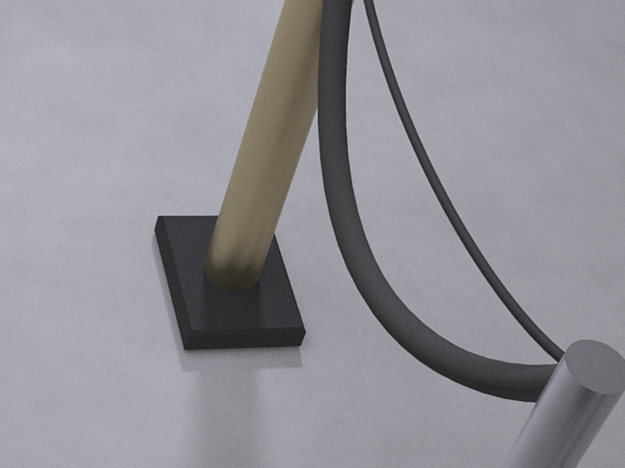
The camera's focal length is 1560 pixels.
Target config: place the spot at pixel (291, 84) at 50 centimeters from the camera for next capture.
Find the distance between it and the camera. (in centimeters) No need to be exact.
70
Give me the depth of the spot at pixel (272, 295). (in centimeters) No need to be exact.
80
